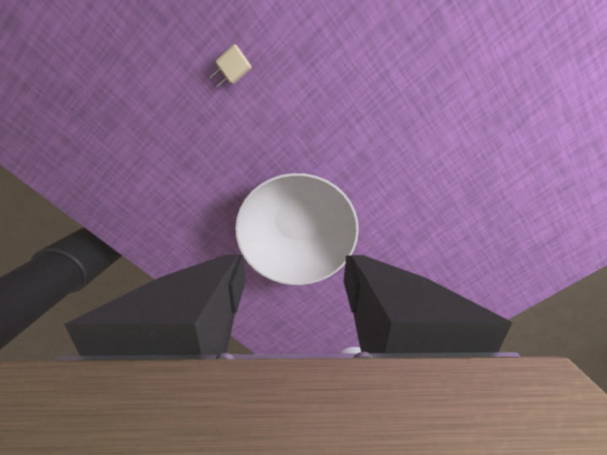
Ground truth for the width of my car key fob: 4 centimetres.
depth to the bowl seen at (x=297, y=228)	44 centimetres
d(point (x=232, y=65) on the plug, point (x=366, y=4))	18 centimetres
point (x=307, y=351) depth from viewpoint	56 centimetres
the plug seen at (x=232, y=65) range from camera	33 centimetres
